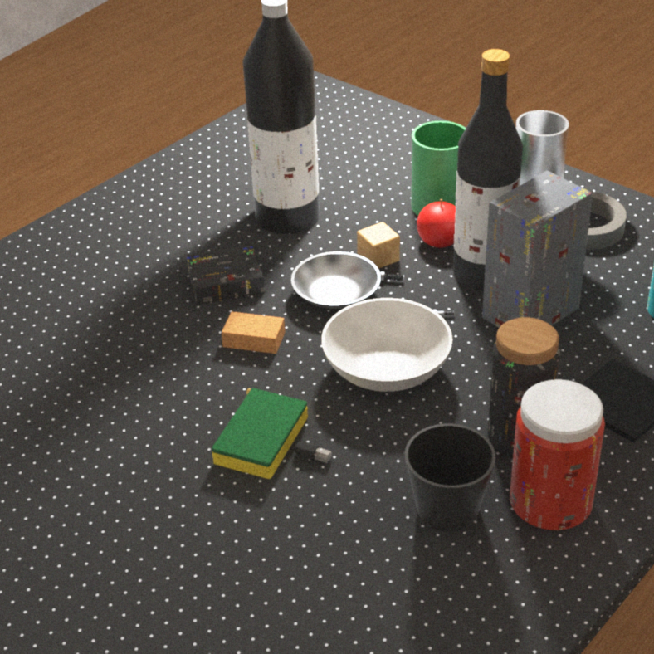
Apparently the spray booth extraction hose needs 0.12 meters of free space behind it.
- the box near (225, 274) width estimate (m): 0.09
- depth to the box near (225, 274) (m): 1.53
